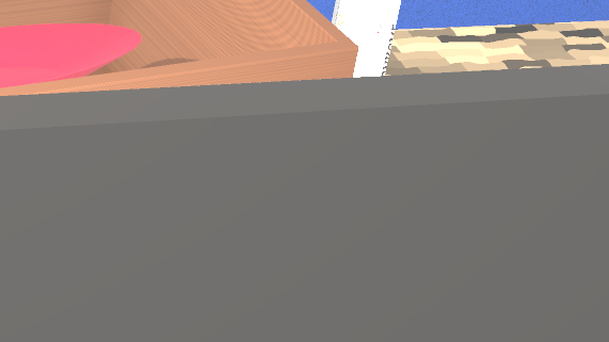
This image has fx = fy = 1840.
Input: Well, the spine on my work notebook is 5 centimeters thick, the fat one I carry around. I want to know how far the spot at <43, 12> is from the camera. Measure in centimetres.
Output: 133.9
